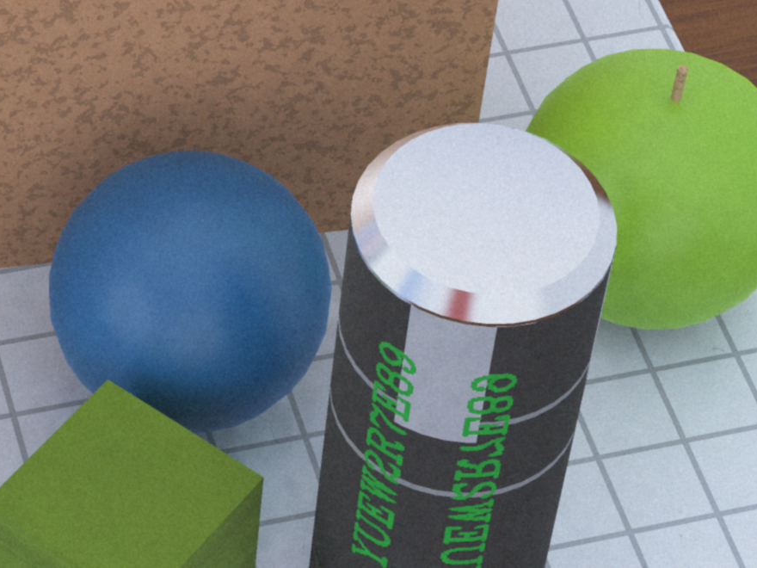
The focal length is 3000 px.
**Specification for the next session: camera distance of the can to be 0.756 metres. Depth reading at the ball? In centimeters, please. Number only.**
67.4

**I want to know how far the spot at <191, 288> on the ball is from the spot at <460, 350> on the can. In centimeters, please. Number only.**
10.3

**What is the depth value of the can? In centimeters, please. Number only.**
58.6

